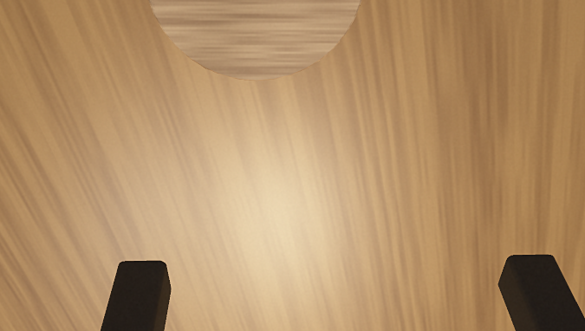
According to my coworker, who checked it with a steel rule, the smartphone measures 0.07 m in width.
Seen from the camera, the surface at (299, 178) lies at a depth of 0.191 m.
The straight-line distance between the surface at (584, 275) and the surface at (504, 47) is 0.104 m.
